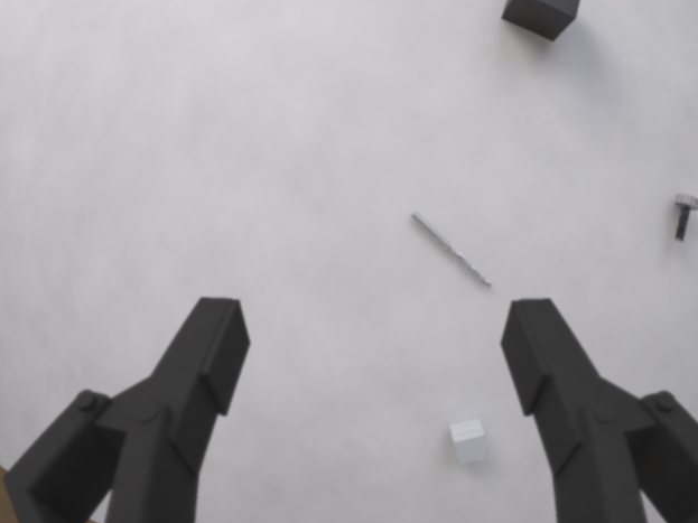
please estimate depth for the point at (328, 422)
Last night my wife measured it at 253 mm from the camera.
253 mm
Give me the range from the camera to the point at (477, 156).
roughly 217 mm
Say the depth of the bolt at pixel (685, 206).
roughly 191 mm
